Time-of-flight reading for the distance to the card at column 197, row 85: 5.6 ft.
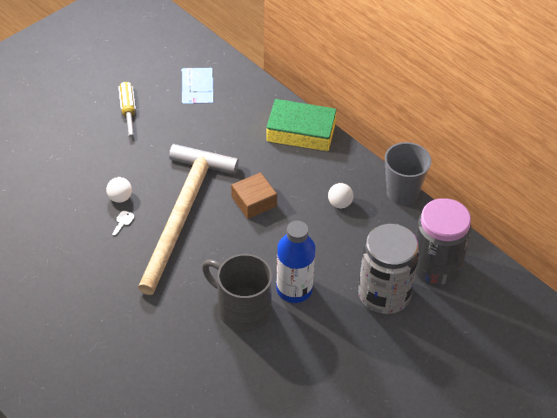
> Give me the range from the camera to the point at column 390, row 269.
About 4.5 ft
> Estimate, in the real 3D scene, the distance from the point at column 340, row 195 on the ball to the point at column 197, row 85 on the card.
About 1 ft
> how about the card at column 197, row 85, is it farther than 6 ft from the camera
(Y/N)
N
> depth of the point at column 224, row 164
About 5.2 ft
